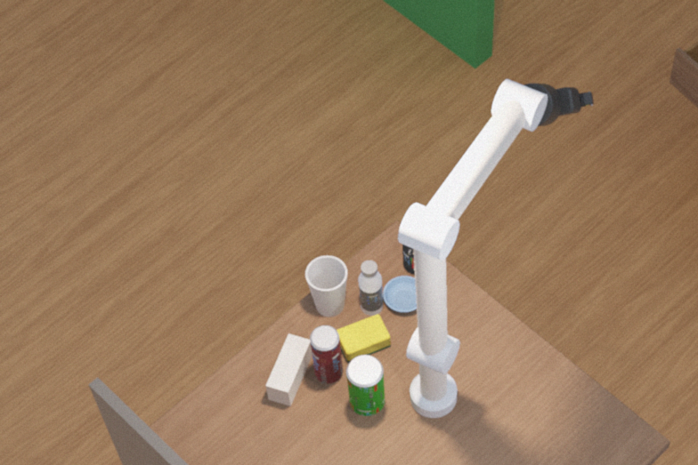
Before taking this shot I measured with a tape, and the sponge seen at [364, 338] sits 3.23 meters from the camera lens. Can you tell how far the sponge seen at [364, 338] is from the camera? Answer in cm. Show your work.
Distance = 323.0 cm, as given
Answer: 323.0 cm
